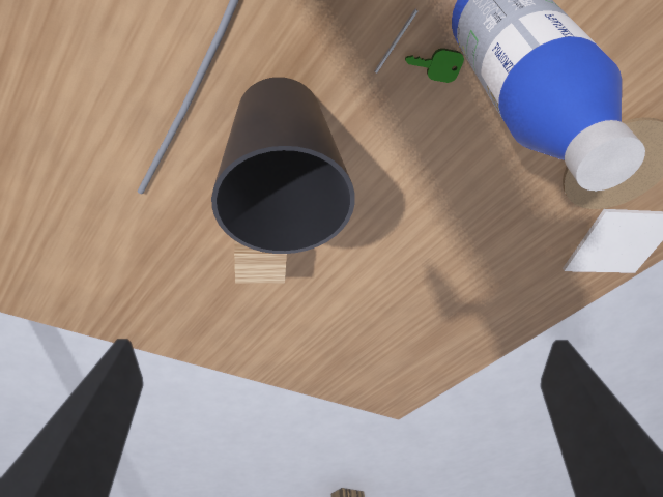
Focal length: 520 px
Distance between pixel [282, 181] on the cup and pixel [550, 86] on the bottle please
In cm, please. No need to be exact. about 20 cm
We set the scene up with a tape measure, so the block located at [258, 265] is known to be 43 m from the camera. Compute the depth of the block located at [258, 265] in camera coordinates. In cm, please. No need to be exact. It looks closer to 43 cm, so I'd double-check that 43 m.
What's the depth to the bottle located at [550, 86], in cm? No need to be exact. about 25 cm
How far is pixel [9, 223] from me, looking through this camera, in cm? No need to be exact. about 43 cm
